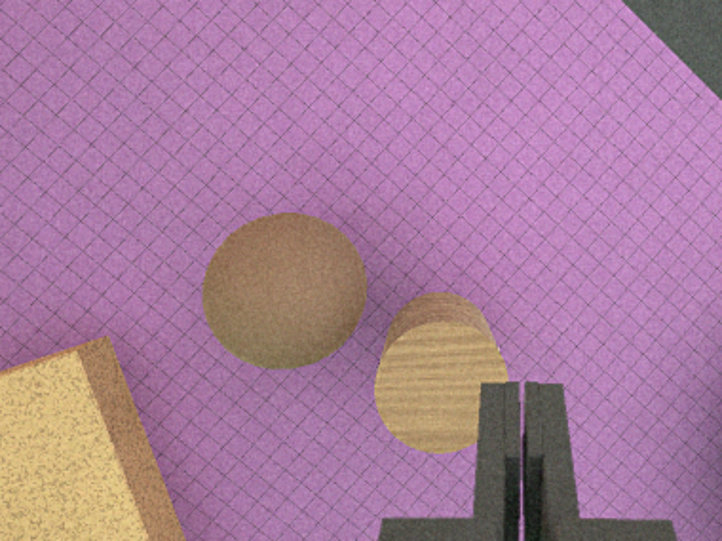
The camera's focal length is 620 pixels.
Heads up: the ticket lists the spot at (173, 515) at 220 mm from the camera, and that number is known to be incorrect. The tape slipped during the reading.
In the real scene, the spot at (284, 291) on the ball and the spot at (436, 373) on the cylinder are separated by 56 mm, point to point.
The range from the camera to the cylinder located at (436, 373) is 212 mm.
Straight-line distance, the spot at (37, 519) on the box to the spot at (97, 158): 133 mm.
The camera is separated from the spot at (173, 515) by 288 mm.
